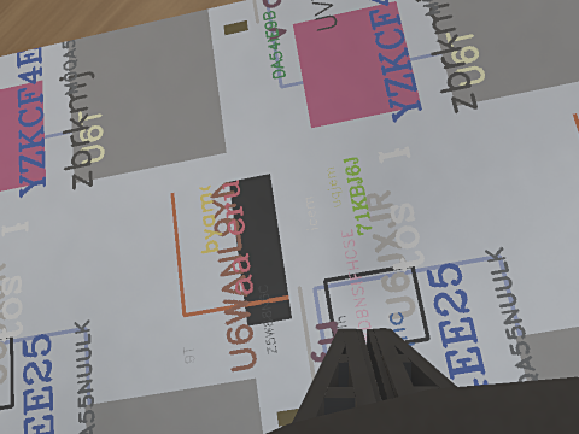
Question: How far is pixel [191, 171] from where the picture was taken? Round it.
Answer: Around 0.14 meters

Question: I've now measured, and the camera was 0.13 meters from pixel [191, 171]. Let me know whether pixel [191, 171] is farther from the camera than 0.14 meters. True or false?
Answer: False

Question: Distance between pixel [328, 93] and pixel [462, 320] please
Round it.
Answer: Around 0.07 meters

